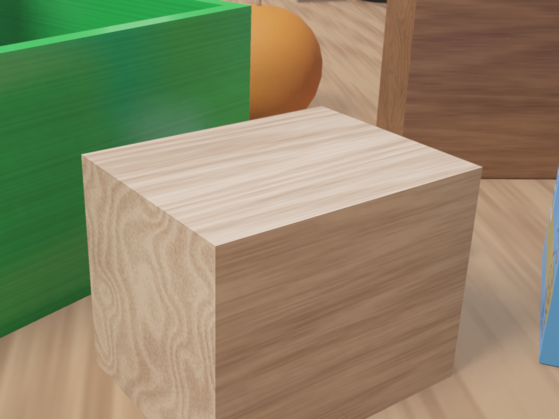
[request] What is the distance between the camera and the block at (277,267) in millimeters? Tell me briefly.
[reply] 151 mm.
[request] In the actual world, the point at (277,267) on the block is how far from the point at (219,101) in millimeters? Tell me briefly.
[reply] Around 115 mm.
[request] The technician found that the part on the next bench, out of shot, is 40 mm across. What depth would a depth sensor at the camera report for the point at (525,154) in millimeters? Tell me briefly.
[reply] 323 mm, roughly.
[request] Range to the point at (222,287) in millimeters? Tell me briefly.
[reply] The camera is 144 mm from the point at (222,287).
